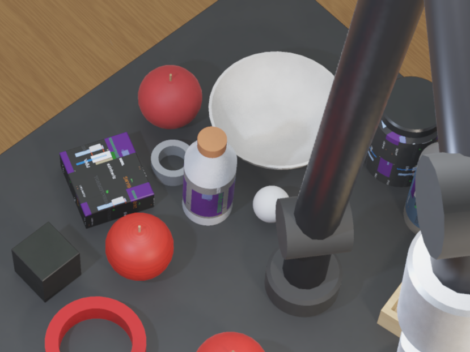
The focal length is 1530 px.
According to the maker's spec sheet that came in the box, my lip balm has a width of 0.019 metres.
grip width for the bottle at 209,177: 0.05 metres
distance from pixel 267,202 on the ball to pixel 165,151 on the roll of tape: 0.14 metres
